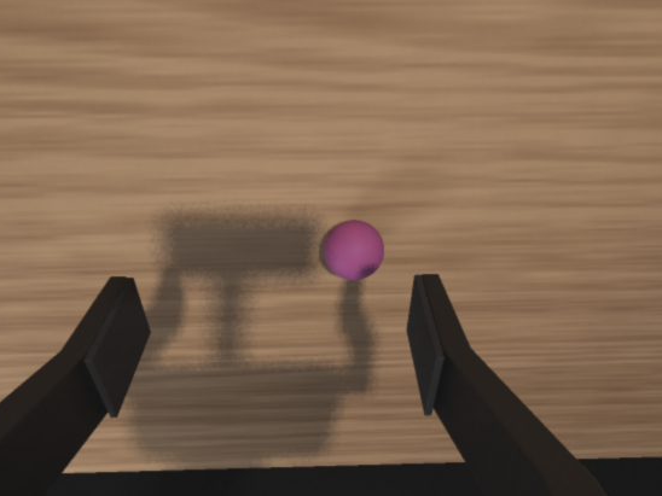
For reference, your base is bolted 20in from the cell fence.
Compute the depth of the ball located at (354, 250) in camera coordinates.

In camera coordinates, the ball located at (354, 250) has a depth of 8.1in.

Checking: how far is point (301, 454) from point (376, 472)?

From point (301, 454) to point (376, 472) it is 14.4in.

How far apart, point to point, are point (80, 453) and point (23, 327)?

The vector from point (80, 453) to point (23, 327) has a length of 5in.

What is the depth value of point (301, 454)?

The distance between the lens and point (301, 454) is 13.5in.

